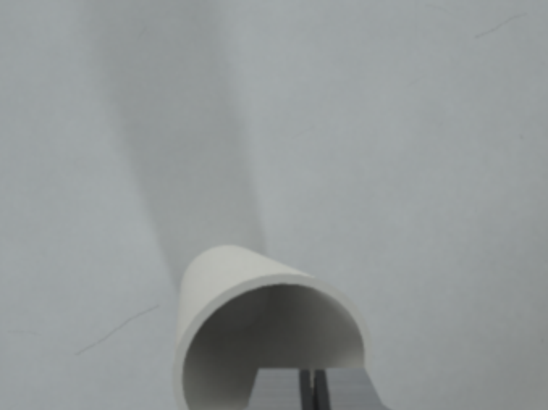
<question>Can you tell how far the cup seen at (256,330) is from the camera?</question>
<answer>Depth: 9 in.</answer>
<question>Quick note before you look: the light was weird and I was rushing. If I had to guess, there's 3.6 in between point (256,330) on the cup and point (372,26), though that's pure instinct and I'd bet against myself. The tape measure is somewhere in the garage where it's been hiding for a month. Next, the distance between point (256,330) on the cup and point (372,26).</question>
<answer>It's about 6.4 in.</answer>
